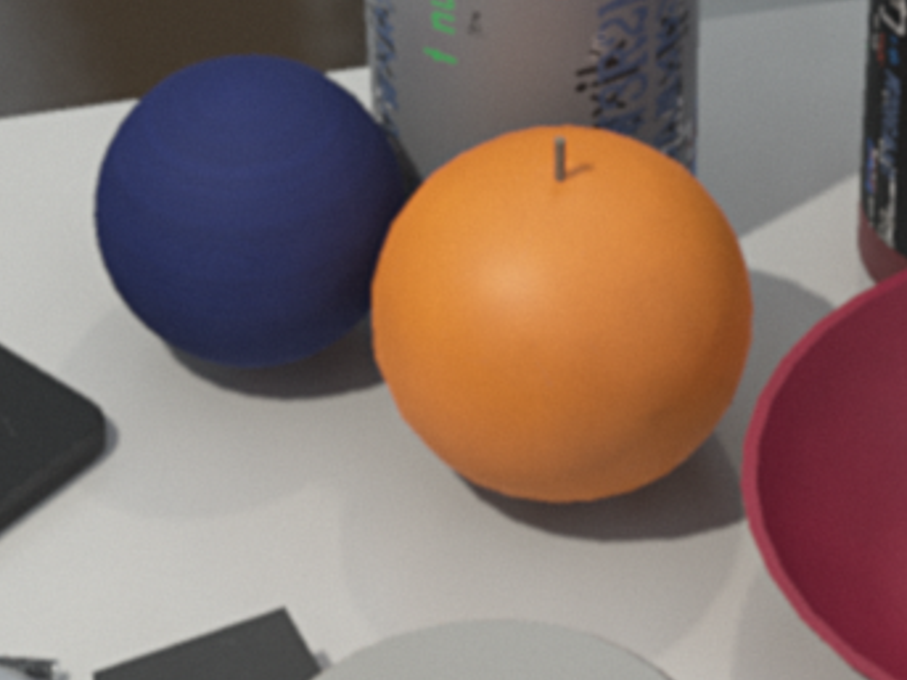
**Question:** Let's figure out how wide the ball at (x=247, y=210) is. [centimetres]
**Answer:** 6.4

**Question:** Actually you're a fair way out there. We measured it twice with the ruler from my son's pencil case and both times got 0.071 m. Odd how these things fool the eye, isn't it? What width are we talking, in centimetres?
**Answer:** 7.1

